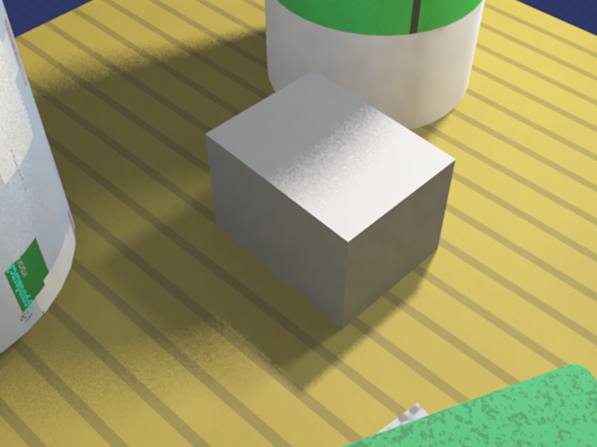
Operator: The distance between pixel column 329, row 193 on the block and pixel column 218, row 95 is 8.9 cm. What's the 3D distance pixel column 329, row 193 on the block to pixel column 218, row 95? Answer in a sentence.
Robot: The vector from pixel column 329, row 193 on the block to pixel column 218, row 95 has a length of 8.9 cm.
